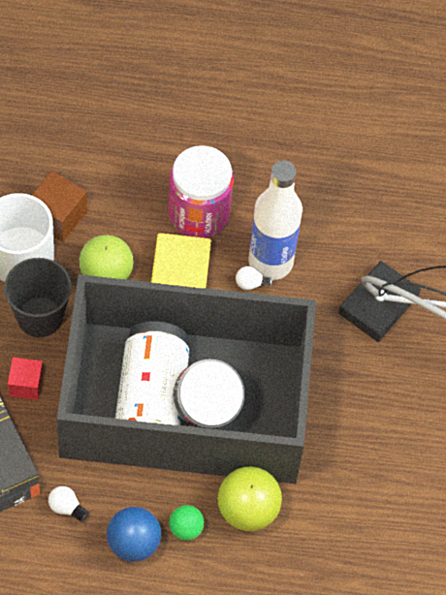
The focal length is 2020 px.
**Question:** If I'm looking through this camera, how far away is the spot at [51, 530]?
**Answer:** about 2.51 m

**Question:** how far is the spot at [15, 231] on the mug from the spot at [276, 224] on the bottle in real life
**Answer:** about 0.37 m

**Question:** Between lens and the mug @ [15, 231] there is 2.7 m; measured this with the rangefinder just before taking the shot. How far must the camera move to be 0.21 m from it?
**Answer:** 2.49 m

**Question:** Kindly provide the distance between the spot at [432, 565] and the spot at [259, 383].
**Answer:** about 0.32 m

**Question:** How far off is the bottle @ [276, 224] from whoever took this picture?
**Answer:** about 2.56 m

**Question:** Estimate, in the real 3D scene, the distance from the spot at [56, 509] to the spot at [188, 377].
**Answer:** about 0.23 m

